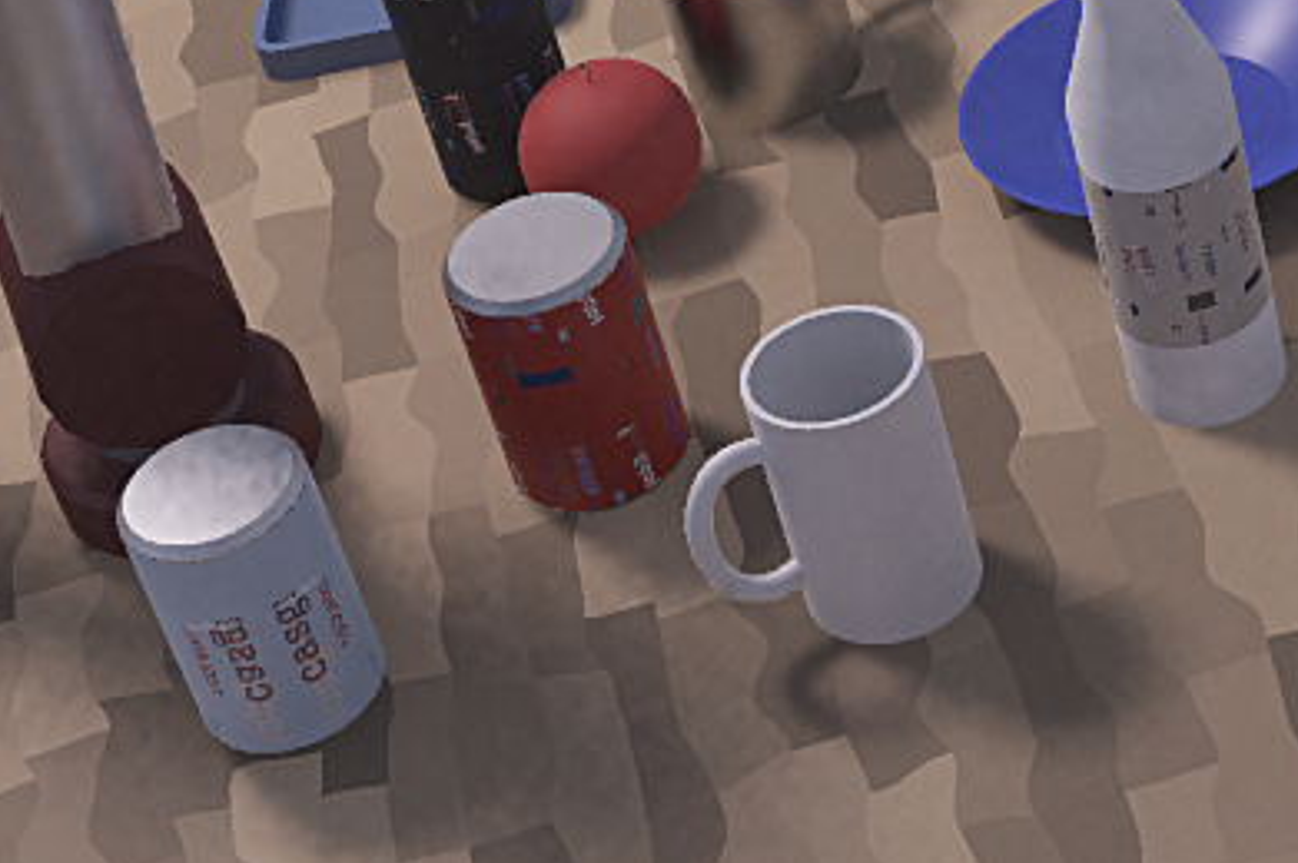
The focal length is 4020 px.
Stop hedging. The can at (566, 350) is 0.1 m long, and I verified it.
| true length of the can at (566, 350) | 0.1 m |
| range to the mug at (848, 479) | 1.14 m |
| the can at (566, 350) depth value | 1.21 m |
